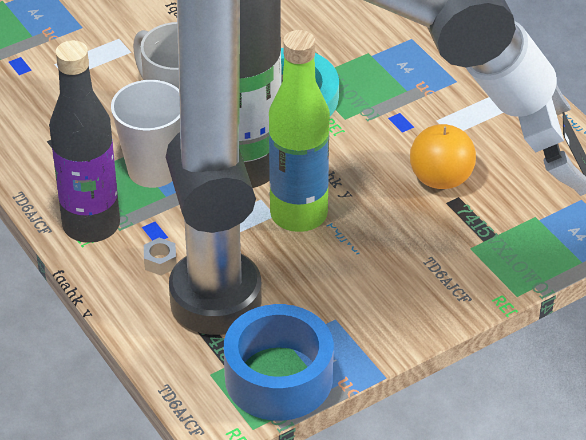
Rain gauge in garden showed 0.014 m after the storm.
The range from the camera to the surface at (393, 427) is 2.5 m.
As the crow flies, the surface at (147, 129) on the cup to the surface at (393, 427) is 0.8 m.
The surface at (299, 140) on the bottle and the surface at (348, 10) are 0.4 m apart.
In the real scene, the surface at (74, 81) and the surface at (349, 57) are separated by 0.4 m, point to point.
